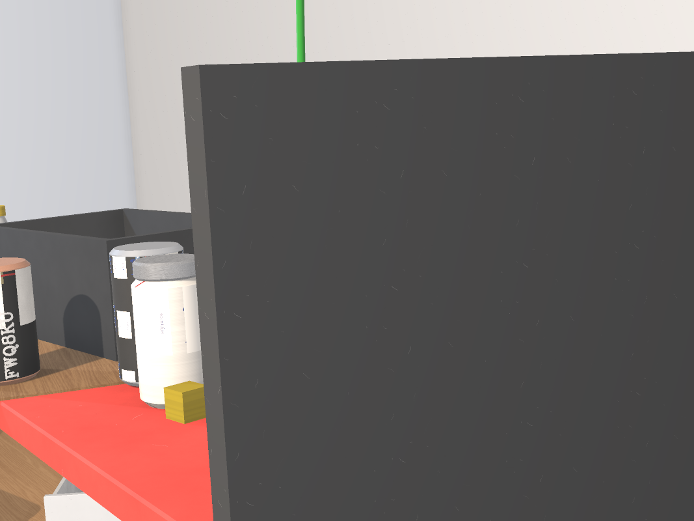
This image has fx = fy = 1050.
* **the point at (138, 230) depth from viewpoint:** 133.4 cm
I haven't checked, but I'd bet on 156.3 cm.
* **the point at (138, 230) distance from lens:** 133.4 cm
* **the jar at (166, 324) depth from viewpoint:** 84.8 cm
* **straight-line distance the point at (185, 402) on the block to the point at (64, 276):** 33.3 cm
